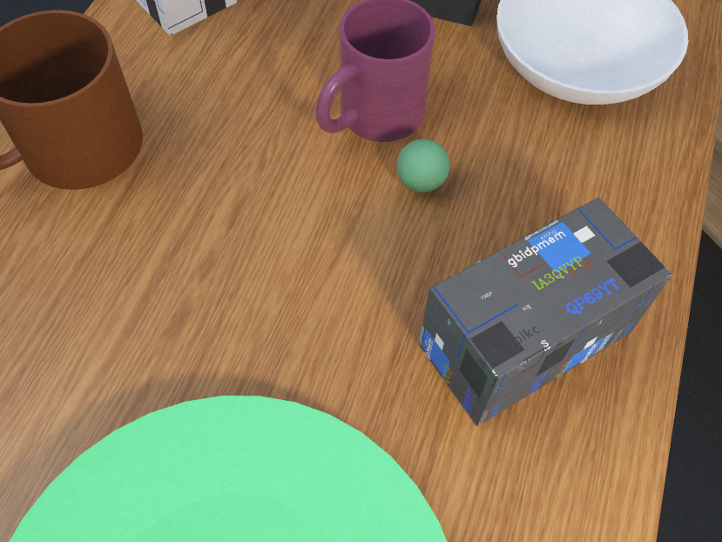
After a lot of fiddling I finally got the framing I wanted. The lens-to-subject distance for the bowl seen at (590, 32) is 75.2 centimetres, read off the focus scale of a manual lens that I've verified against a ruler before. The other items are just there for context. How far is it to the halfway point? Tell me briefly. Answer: Going by the figure you gave, it's 37.6 centimetres.
